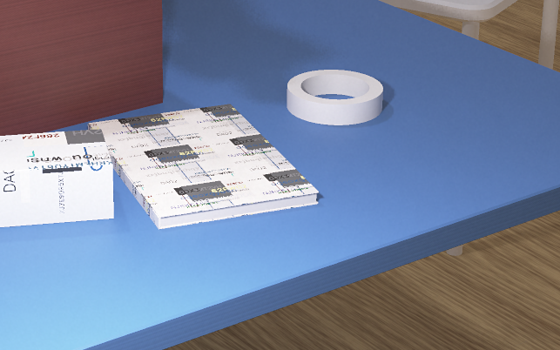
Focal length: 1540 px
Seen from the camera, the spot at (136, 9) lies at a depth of 165 centimeters.
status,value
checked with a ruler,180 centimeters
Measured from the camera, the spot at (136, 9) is 180 centimeters away.
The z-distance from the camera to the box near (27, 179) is 154 centimeters.
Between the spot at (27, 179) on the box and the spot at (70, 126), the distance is 27 centimeters.
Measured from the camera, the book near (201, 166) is 167 centimeters away.
